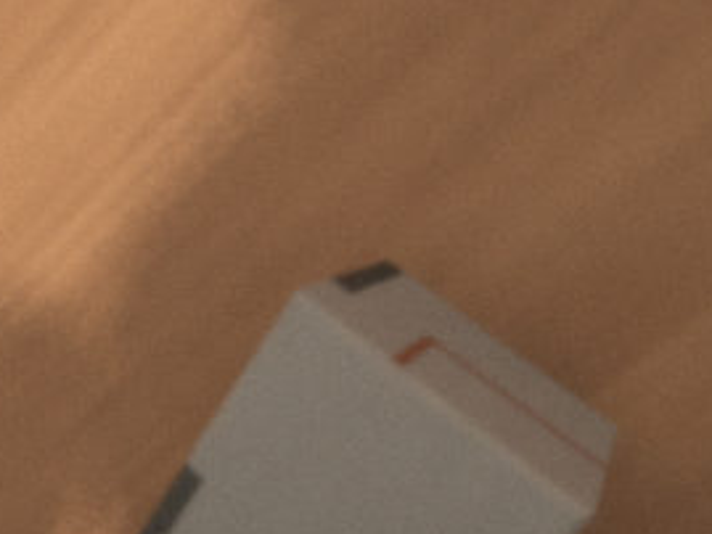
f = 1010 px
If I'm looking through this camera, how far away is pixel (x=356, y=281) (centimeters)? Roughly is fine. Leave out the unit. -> 10
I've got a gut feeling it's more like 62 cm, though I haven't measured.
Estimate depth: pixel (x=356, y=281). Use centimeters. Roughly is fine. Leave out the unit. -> 10
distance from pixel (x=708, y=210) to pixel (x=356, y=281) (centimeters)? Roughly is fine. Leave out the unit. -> 4
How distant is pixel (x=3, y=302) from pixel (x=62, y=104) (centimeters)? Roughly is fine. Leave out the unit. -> 3
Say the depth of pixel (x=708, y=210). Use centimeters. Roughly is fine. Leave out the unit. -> 11
